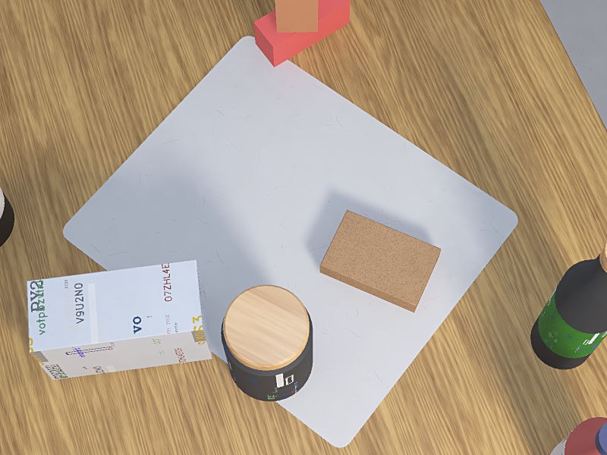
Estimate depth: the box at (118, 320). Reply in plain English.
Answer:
Relative to the camera, the box at (118, 320) sits at a depth of 37.8 inches.
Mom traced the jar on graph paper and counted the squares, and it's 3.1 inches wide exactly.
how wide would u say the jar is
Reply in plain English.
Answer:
The width of the jar is 3.1 inches.
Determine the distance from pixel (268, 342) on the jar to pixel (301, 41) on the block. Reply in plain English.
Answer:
From pixel (268, 342) on the jar to pixel (301, 41) on the block it is 14.9 inches.
